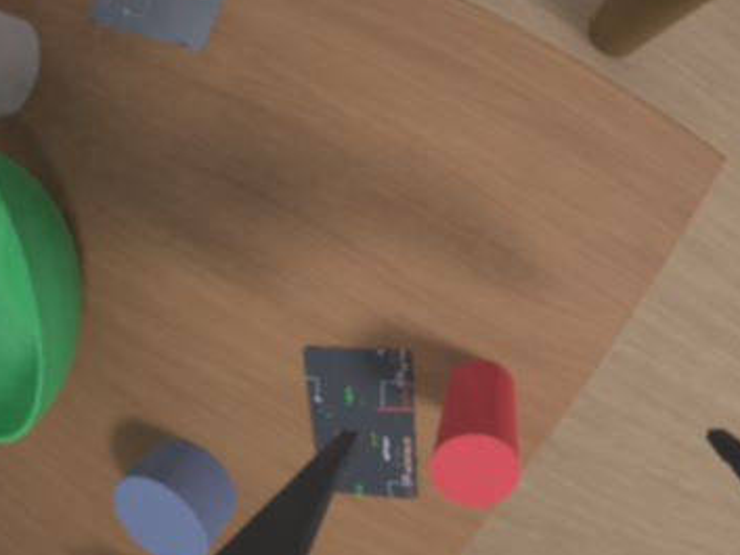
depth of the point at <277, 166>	0.233 meters
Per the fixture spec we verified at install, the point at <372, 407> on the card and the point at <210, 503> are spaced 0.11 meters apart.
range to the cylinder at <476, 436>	0.173 meters
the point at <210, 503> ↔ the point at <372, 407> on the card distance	0.11 meters
